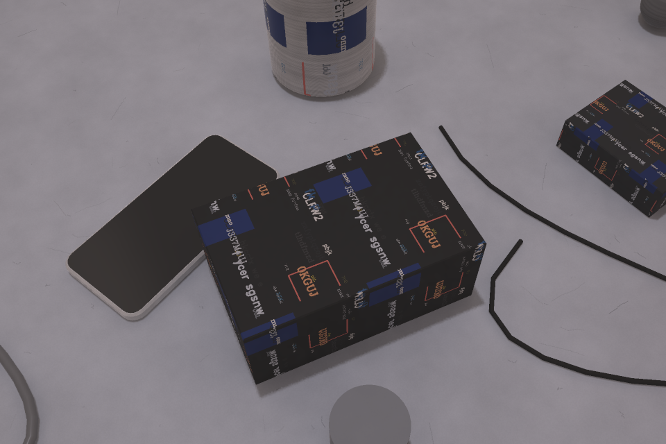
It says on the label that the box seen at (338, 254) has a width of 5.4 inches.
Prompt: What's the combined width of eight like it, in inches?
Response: 43.2 inches

